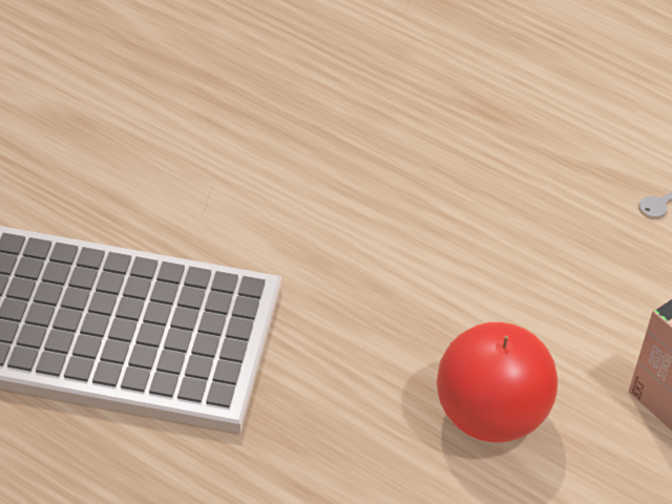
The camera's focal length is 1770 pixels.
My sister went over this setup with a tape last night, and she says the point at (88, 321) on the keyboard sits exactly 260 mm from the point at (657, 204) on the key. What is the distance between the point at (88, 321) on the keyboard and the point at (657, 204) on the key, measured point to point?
260 mm
